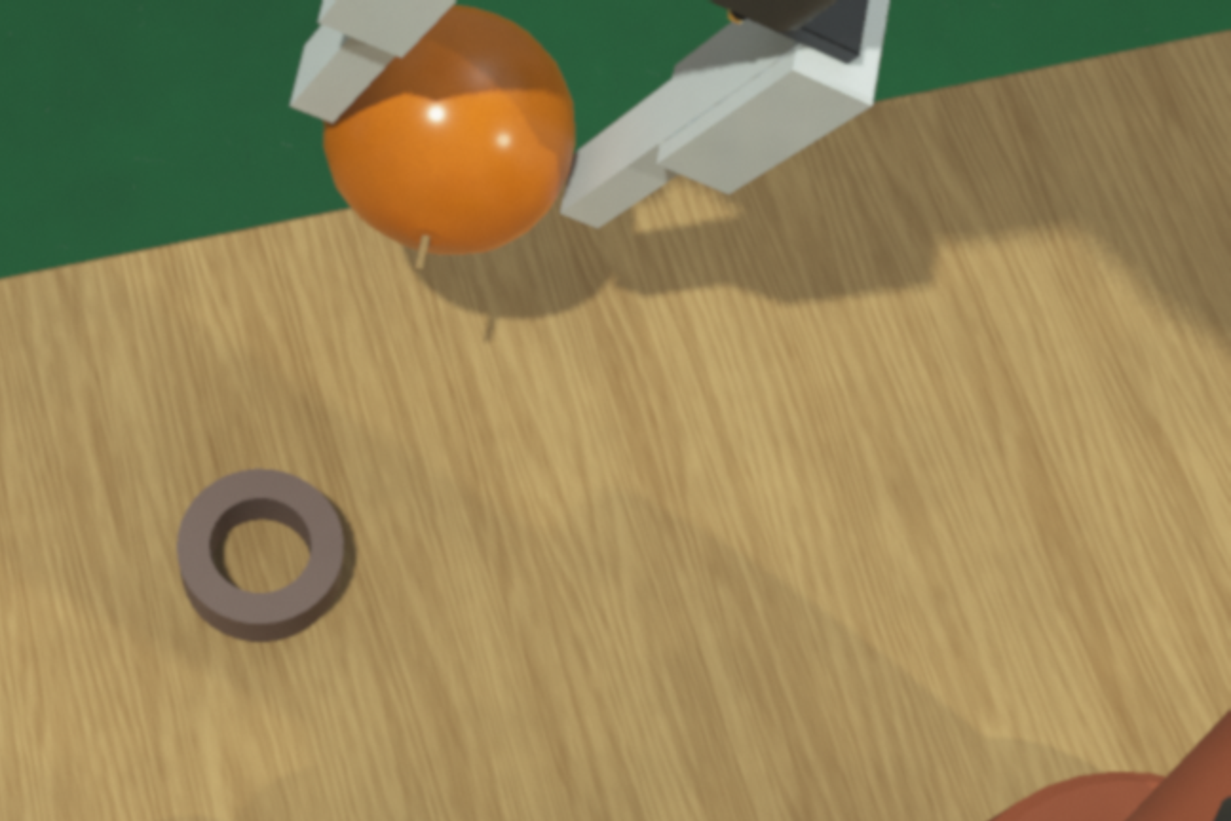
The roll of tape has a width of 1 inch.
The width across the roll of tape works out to 1 inch.
